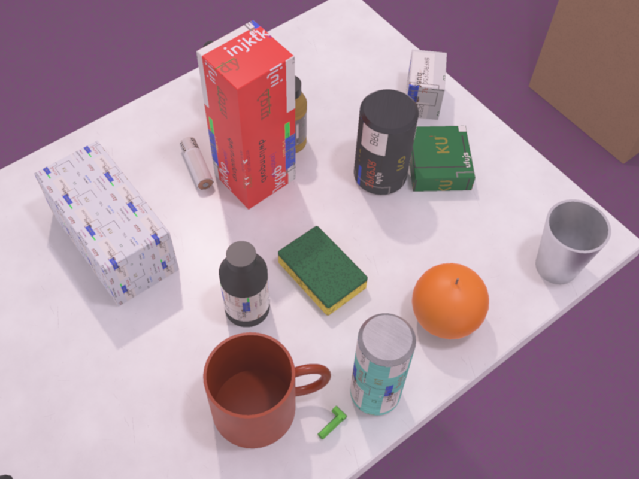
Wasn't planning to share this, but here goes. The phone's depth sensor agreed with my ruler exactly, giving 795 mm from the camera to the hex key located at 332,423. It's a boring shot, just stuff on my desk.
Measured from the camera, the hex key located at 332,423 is 795 mm away.
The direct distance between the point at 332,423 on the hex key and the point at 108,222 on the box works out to 314 mm.
